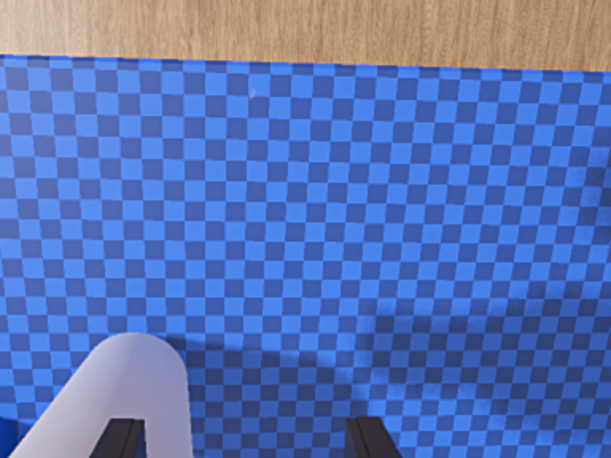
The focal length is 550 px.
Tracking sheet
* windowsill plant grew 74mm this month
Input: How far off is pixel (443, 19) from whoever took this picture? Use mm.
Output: 1098mm.
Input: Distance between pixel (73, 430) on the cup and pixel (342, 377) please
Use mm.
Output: 146mm.
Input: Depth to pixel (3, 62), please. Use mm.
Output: 220mm.
